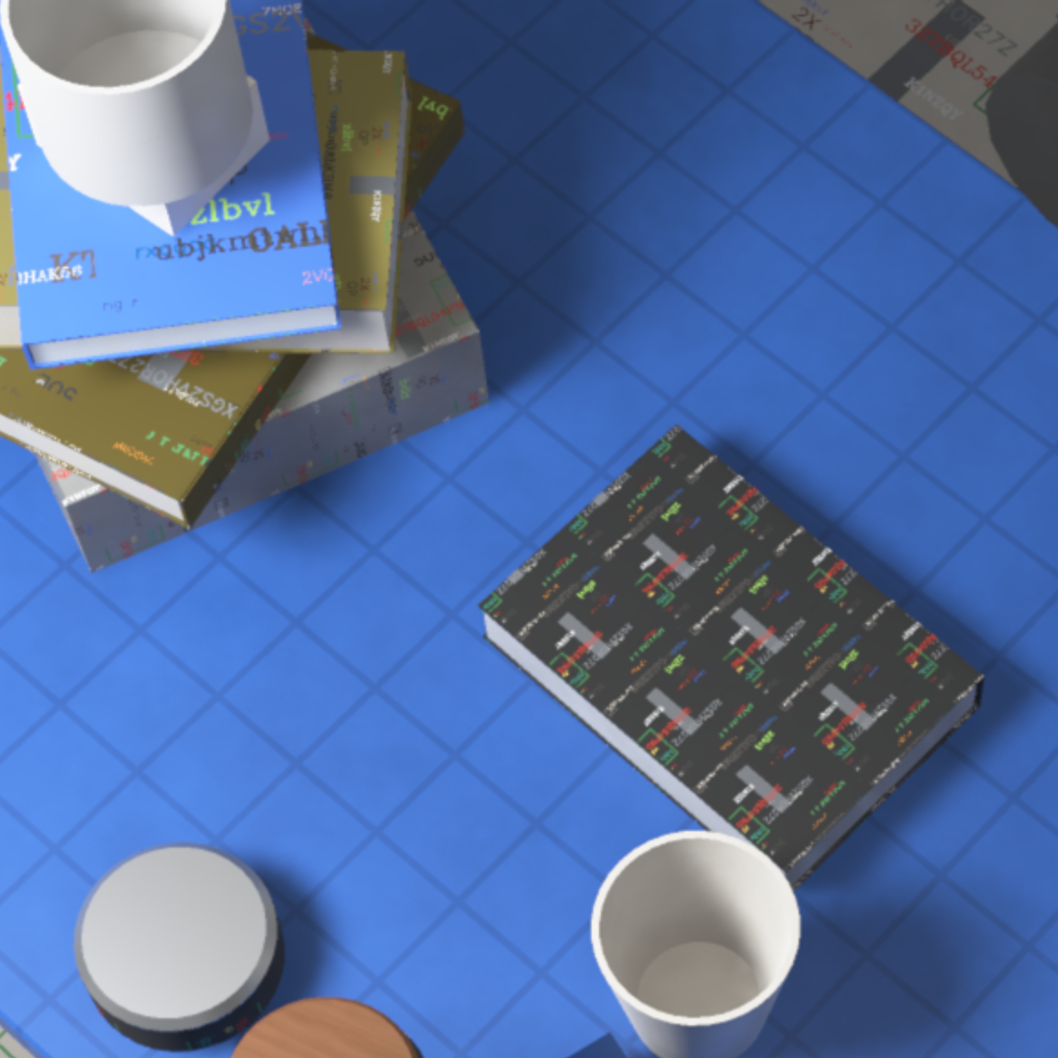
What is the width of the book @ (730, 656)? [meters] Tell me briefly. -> The width across the book @ (730, 656) works out to 0.13 m.
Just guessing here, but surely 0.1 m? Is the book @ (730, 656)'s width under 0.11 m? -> No
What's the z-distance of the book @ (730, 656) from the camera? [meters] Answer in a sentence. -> The camera sees the book @ (730, 656) at a depth of 1.43 m.
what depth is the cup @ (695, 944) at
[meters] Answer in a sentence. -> Relative to the camera, the cup @ (695, 944) sits at a depth of 1.4 m.
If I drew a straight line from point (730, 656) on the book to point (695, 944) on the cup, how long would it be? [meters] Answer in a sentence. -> From point (730, 656) on the book to point (695, 944) on the cup it is 0.13 m.
